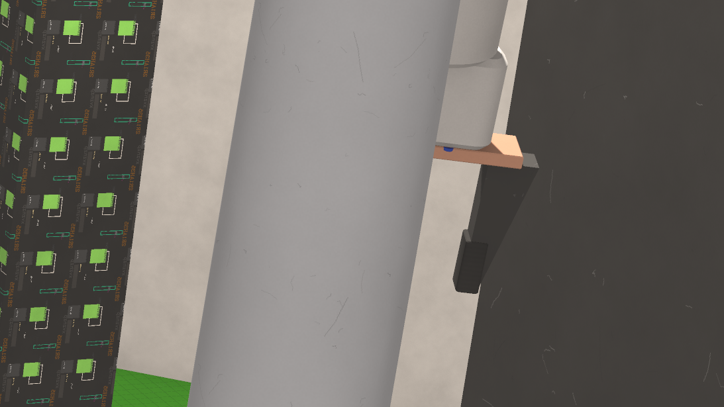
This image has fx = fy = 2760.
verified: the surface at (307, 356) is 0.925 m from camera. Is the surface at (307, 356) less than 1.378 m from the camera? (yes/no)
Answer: Yes.
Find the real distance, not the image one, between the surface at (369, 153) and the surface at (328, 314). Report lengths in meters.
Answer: Around 0.056 m.
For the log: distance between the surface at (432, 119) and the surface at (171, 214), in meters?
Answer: Around 3.332 m.
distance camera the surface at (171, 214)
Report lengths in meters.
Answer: Around 4.255 m.
